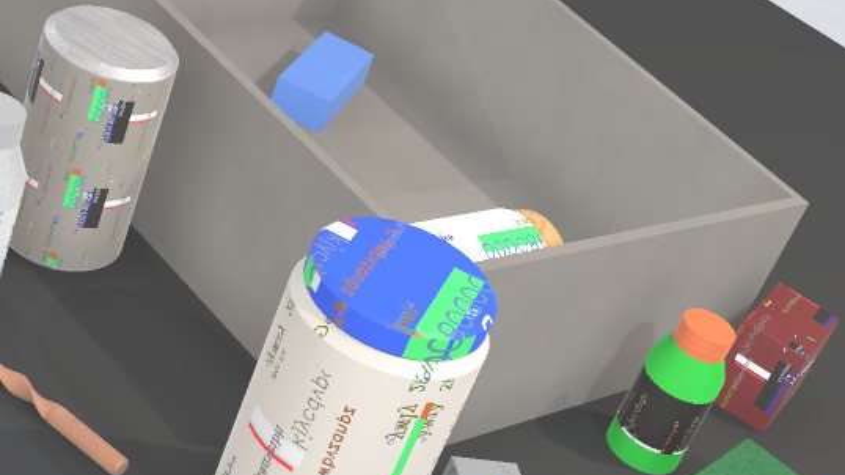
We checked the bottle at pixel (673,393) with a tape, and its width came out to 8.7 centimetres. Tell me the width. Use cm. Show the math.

Actual span = 8.7 cm (as stated)
No estimate is needed, so the answer is 8.7 cm.
